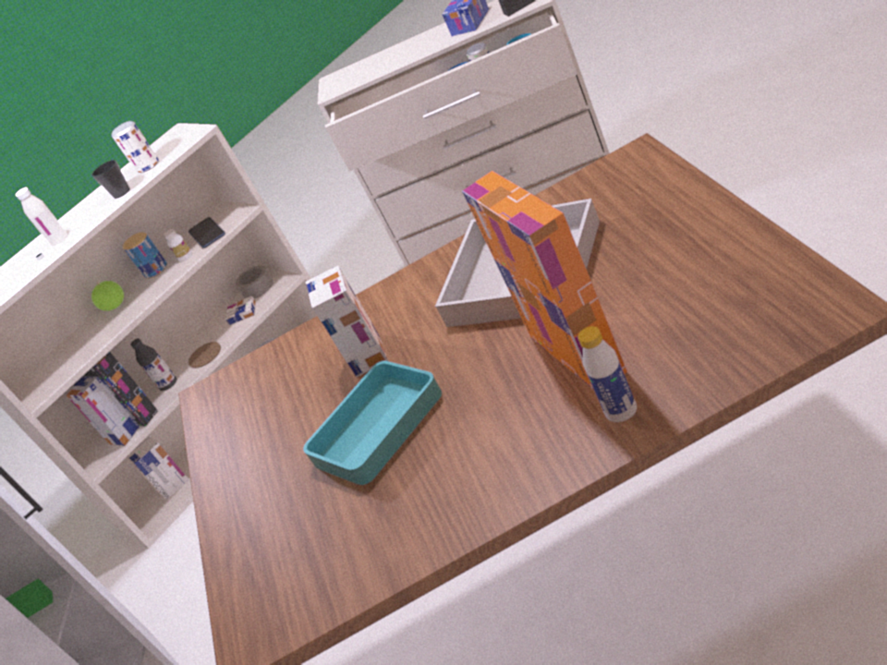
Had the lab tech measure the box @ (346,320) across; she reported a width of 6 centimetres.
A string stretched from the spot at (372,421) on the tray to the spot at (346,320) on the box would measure 15 centimetres.
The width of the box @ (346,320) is 6 centimetres.
